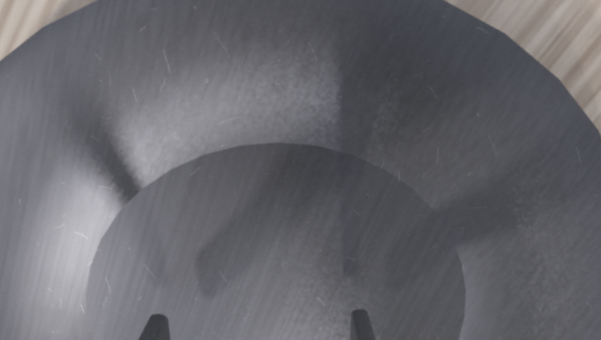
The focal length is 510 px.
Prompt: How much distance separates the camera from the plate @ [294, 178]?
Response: The range from the camera to the plate @ [294, 178] is 12.9cm.

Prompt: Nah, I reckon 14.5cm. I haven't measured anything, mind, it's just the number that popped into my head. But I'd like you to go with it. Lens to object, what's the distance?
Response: The depth at the plate @ [294, 178] is 12.9cm.

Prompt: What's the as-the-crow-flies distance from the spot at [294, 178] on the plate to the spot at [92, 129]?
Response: The vector from the spot at [294, 178] on the plate to the spot at [92, 129] has a length of 4.9cm.

